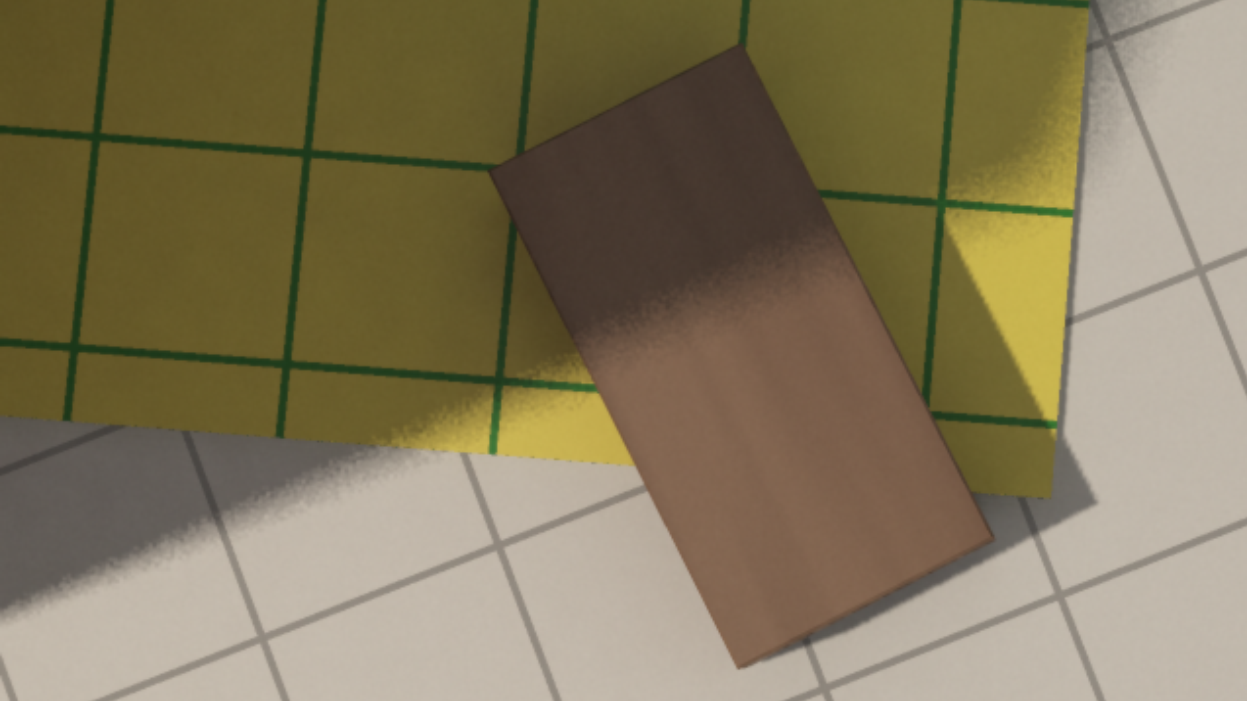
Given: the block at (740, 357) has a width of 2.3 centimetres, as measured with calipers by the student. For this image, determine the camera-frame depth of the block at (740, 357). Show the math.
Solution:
Physical size: about 2.3 cm (your figure)
Edge pixels: (613, 421), (867, 291)
Size in the image = sqrt((867 - 613)^2 + (421 - 291)^2) = 285 px
Focal length: about 2890 px
Distance from the camera = focal length * physical size / size in the image = 2890 * 2.3 / 285 = 23.3 cm
